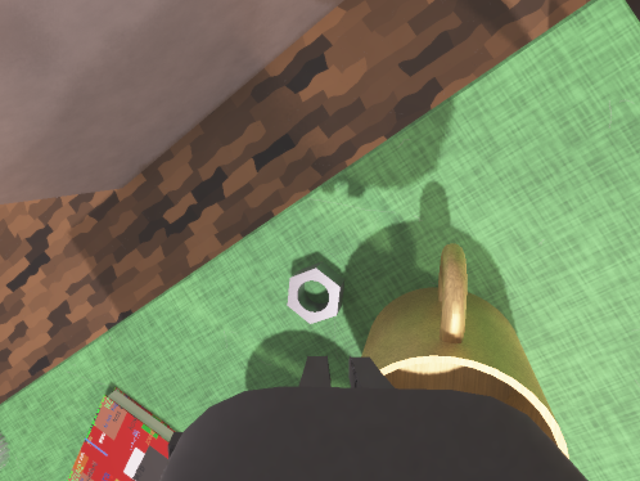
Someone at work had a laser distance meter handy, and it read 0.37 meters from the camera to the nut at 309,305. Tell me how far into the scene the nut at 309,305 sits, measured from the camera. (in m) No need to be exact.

0.37 meters

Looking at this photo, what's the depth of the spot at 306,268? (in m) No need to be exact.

Approx. 0.37 meters

